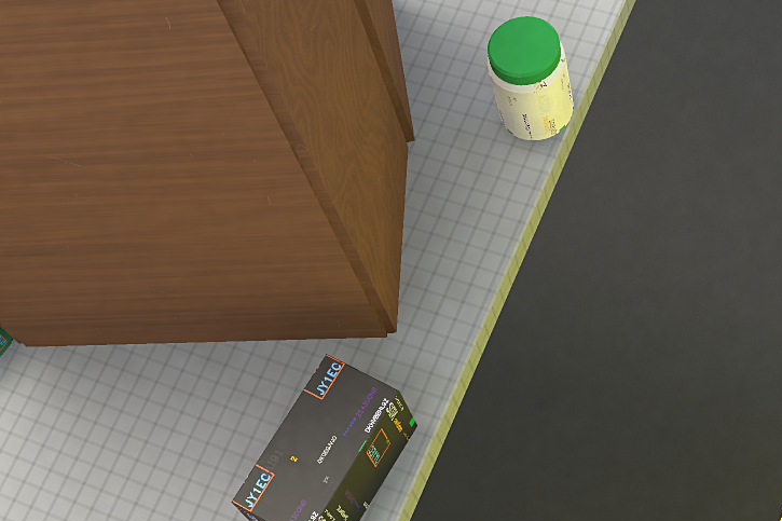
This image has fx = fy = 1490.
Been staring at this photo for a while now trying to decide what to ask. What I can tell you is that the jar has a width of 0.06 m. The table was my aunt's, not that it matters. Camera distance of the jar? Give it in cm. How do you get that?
Actual span = 6.0 cm (your figure)
Endpoints: (492, 85), (566, 71)
Span in the image = sqrt((566 - 492)**2 + (85 - 71)**2) = 75 px
Depth = focal length * actual span / span in the image = 1490 * 6.0 / 75 = 119.2 cm
